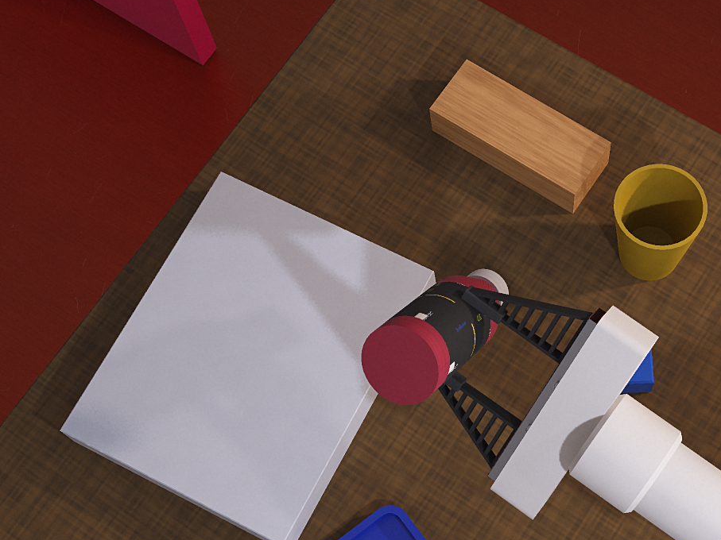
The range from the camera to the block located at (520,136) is 40.2 inches.
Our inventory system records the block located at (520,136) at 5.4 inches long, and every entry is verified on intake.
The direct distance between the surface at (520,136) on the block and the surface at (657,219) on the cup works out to 4.8 inches.
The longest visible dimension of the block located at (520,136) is 5.4 inches.
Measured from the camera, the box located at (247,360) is 38.5 inches away.
